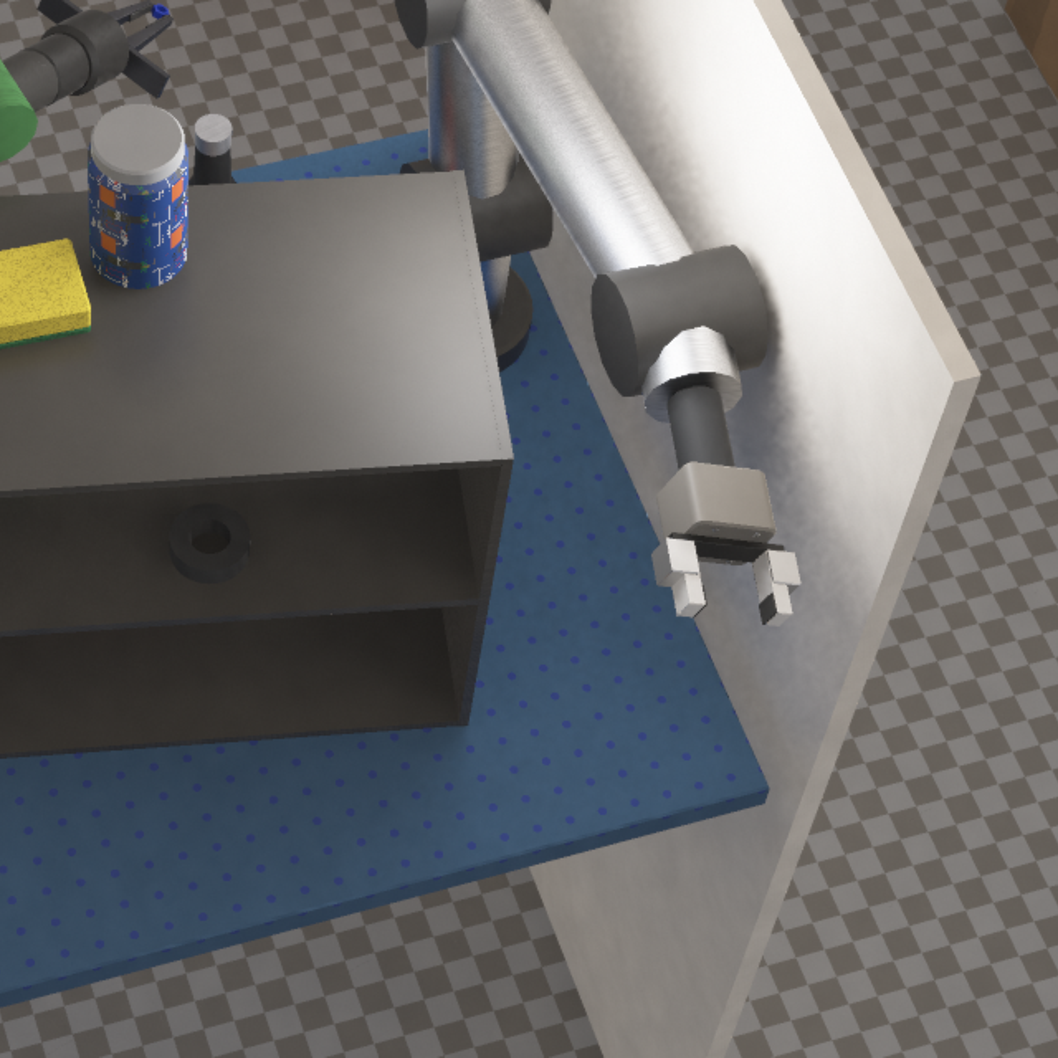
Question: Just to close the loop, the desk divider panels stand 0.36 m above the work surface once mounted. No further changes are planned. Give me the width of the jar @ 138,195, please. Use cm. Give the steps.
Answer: Depth ~ 220.1 cm
Opposite edges: (88, 196), (187, 196)
Size in pixels = 187 - 88 = 99 px
Focal length ~ 3070 px
Actual size = depth * size in pixels / focal length = 220.1 * 99 / 3070 = 7.1 cm
